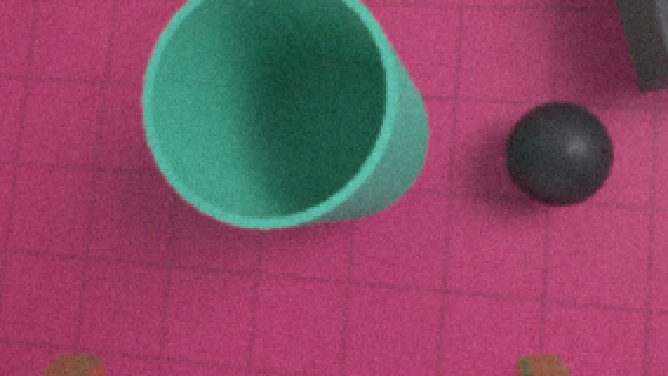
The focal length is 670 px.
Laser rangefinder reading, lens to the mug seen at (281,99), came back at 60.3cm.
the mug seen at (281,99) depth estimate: 60.3cm
